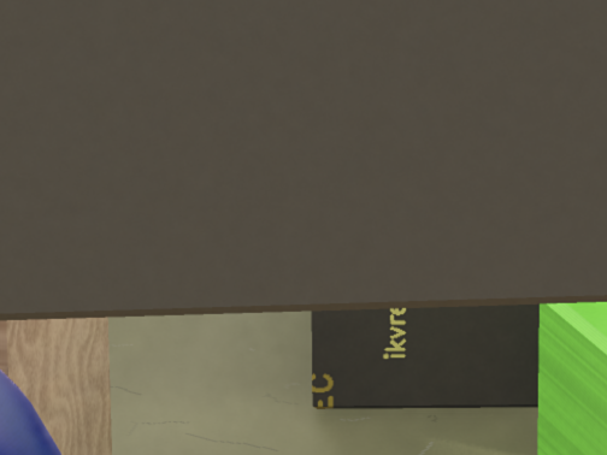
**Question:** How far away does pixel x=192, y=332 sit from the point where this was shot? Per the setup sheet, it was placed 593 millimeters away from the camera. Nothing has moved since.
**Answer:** 593 millimeters

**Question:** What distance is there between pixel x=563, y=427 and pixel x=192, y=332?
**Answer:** 99 millimeters

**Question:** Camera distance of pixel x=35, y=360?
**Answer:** 453 millimeters

